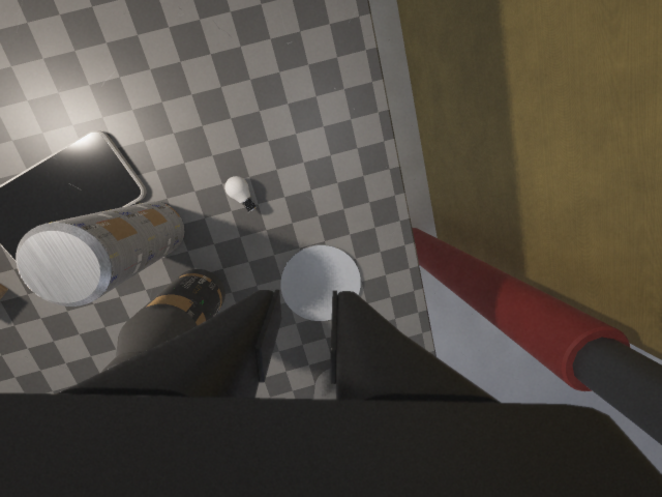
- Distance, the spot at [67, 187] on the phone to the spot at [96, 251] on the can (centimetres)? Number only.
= 16
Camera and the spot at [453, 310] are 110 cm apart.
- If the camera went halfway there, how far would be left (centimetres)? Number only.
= 55
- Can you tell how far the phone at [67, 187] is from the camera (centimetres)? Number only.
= 29
